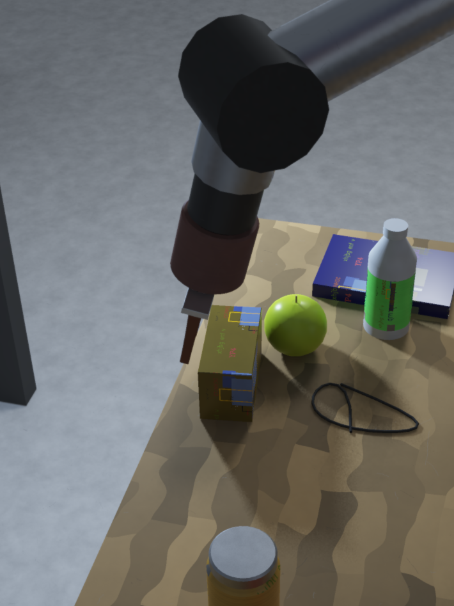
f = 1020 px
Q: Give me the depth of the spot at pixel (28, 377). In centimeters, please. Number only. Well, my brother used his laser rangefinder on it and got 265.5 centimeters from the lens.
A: 265.5
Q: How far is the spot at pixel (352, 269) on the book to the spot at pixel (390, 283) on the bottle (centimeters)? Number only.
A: 15.2
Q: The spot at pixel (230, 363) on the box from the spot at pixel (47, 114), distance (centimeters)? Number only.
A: 297.5
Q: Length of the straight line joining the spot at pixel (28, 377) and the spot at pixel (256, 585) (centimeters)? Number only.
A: 183.9
